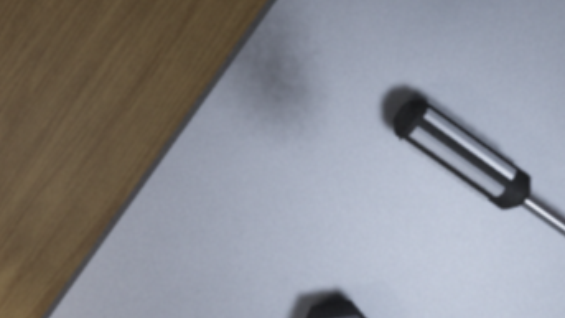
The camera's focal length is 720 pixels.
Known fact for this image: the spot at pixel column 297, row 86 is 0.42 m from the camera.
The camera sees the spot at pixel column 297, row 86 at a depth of 0.42 m.
